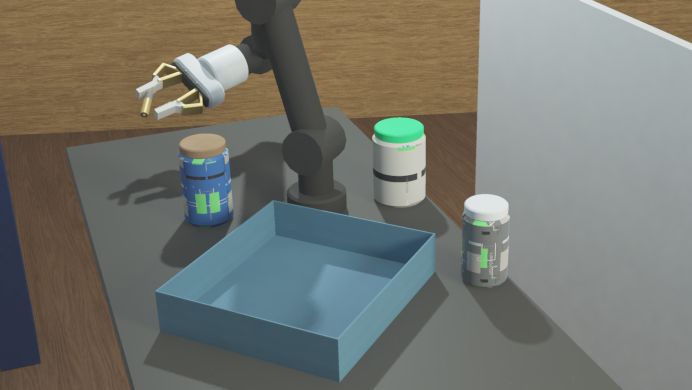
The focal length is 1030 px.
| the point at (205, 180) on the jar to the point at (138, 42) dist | 9.1 feet |
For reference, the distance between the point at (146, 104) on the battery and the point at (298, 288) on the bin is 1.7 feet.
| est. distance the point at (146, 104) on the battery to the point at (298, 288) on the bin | 1.7 feet |
